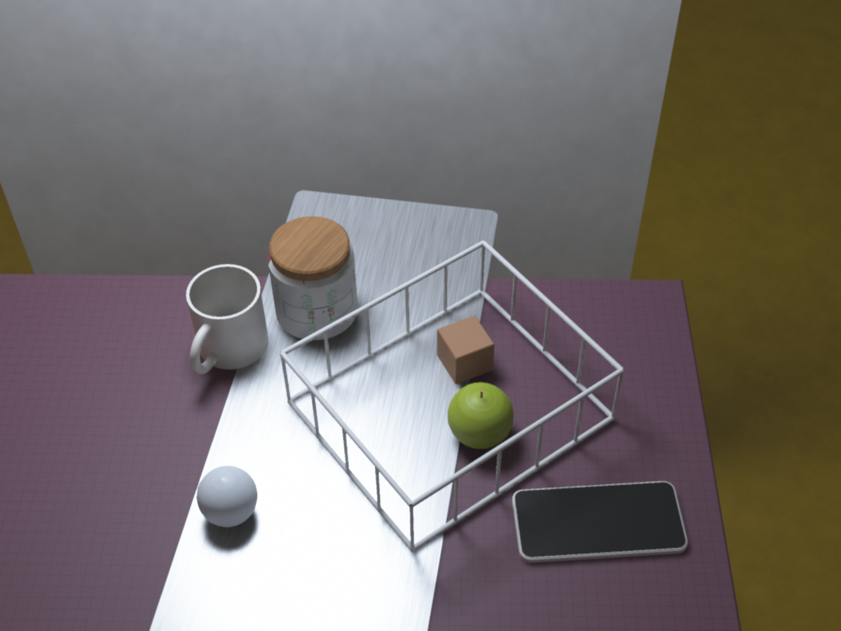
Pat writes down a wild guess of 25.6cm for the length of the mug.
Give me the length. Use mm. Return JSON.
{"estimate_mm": 108}
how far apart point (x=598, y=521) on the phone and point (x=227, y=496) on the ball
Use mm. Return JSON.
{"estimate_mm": 345}
